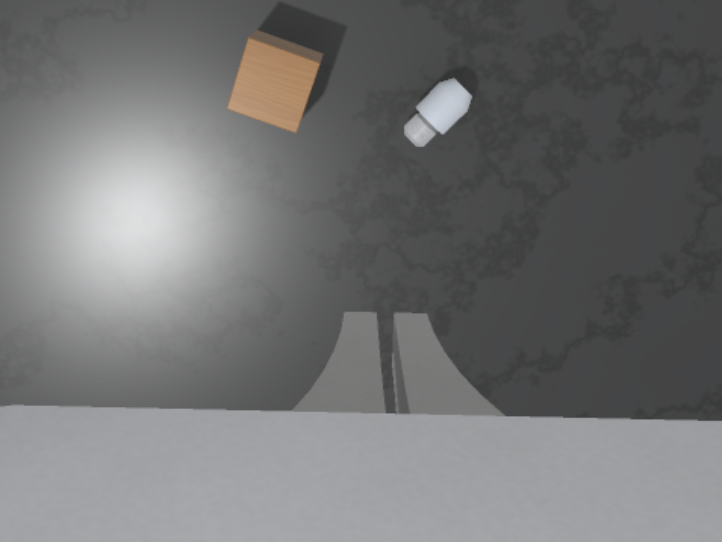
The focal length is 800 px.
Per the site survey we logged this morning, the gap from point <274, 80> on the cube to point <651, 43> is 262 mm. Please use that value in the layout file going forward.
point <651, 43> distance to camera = 558 mm
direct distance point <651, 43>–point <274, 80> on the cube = 262 mm
